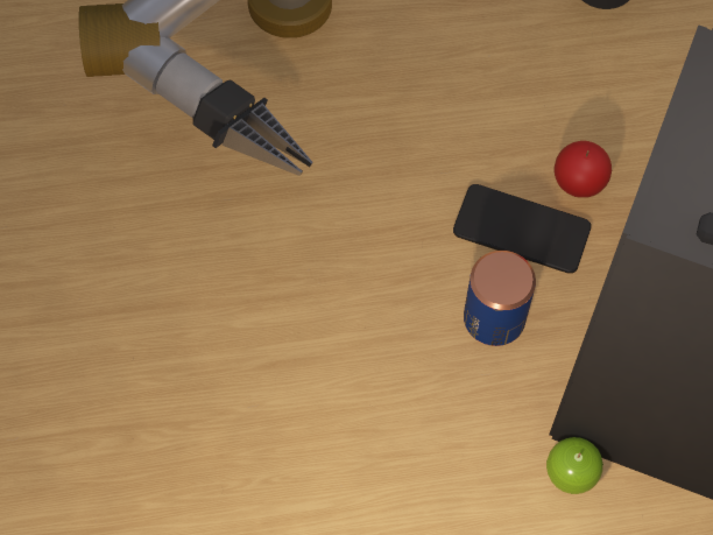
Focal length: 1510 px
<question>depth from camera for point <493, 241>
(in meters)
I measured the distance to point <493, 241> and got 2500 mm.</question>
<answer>It's 2.5 metres.</answer>
